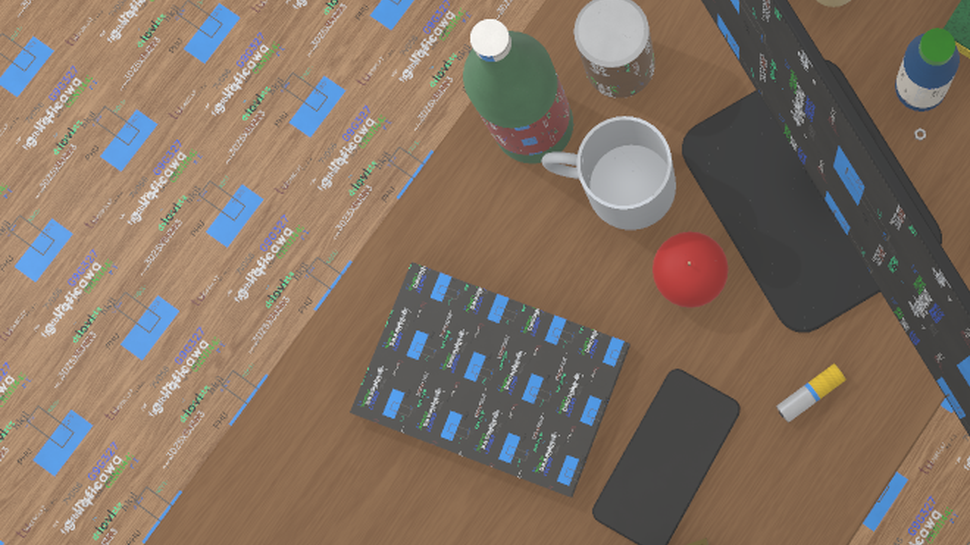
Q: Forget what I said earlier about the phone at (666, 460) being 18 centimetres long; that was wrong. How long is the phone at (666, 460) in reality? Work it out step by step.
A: Distance from the camera ~ 160.1 cm
Edges: (624, 535), (708, 385)
Size in the image = sqrt((708 - 624)**2 + (535 - 385)**2) = 172 px
Focal length ~ 1790 px
Actual size = distance from the camera * size in the image / focal length = 160.1 * 172 / 1790 = 15.4 cm
